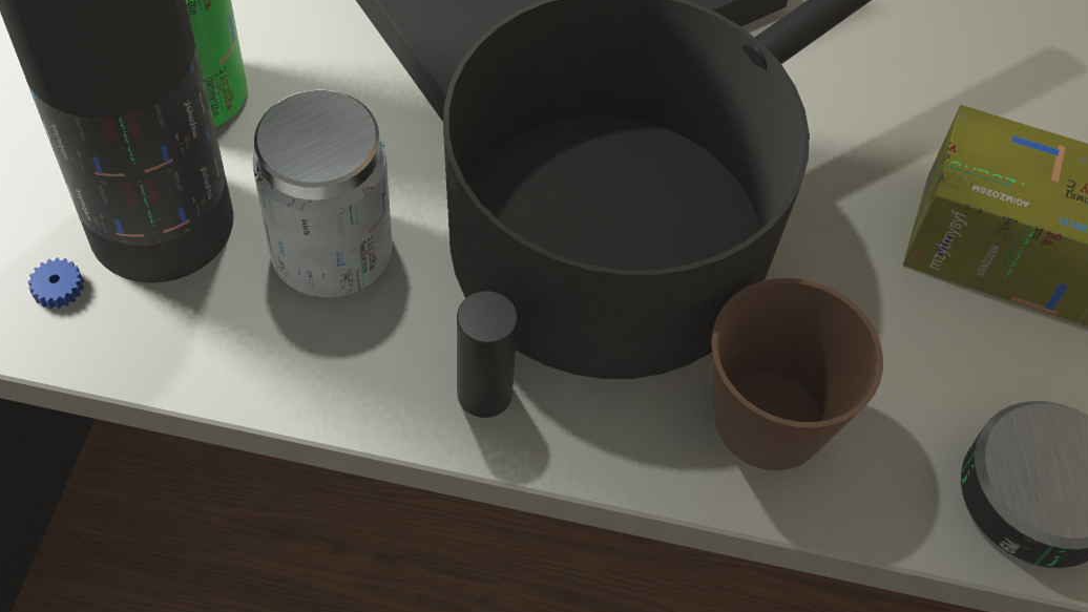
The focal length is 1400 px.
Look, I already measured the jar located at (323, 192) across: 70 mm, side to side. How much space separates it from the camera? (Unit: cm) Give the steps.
True size = 7.0 cm (as stated)
Edges: (260, 200), (388, 186)
Apparent size = √((388 − 260)² + (200 − 186)²) = 129 px
Depth = focal length × true size / apparent size = 1400 × 7.0 / 129 = 76.0 cm
